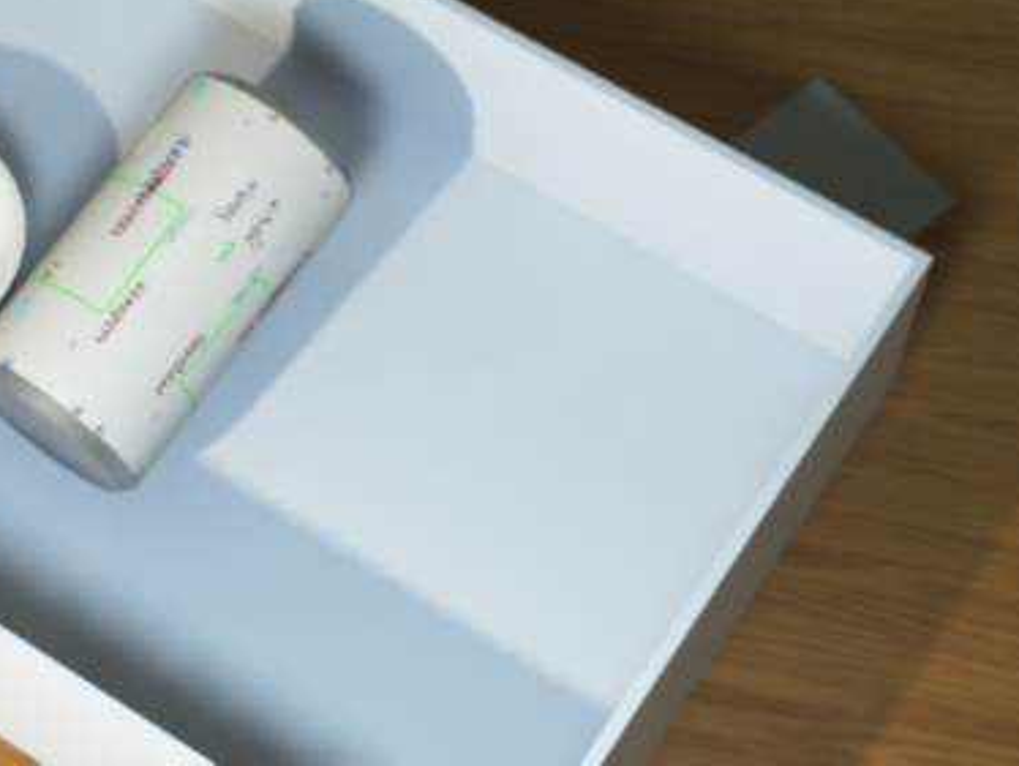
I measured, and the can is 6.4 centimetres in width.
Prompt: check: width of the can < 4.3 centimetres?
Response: no

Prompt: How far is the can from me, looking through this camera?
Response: roughly 91.9 centimetres

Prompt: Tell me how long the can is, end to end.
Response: roughly 12.9 centimetres

